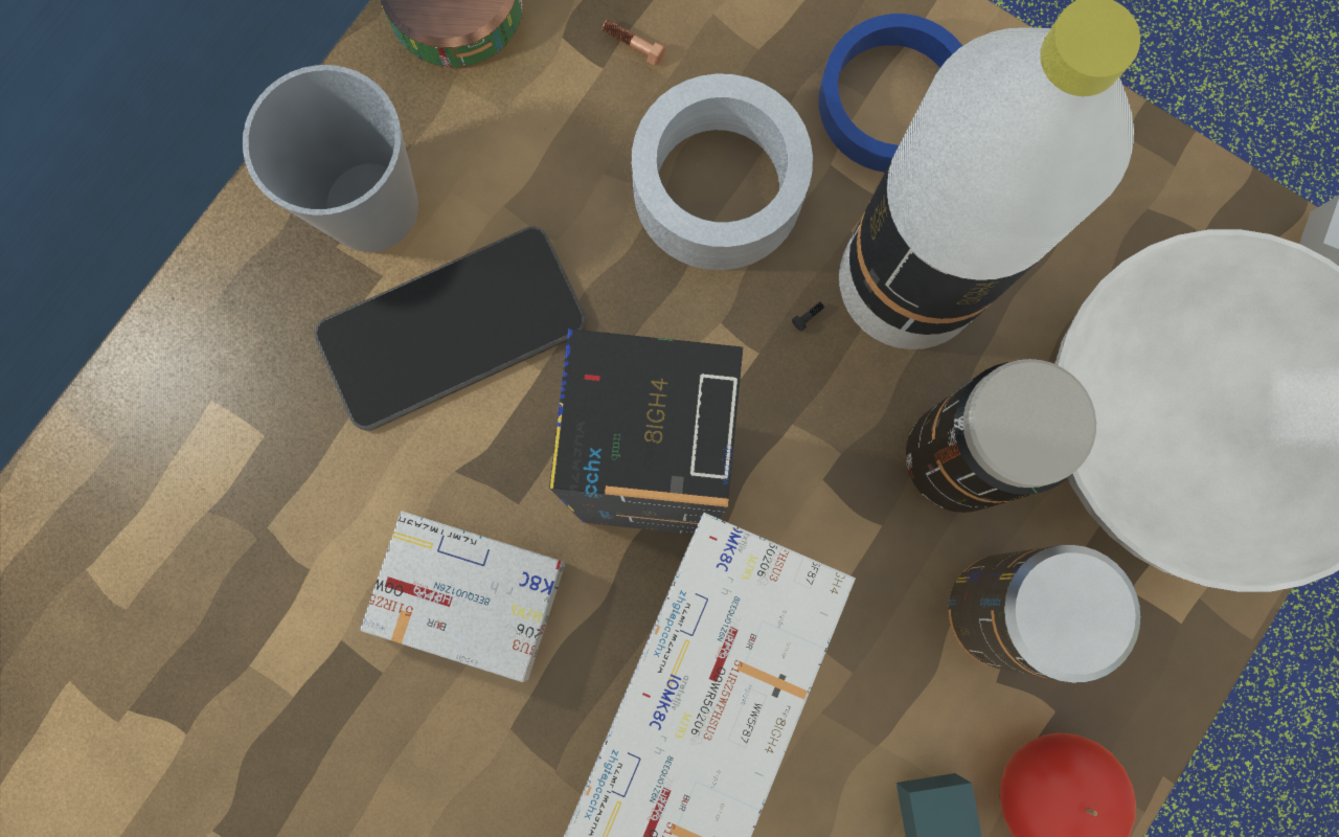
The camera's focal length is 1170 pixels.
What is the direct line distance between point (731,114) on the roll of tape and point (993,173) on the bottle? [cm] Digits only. 27.2
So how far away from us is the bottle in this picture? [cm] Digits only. 46.5
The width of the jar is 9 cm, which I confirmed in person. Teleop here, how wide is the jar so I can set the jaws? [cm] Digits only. 9
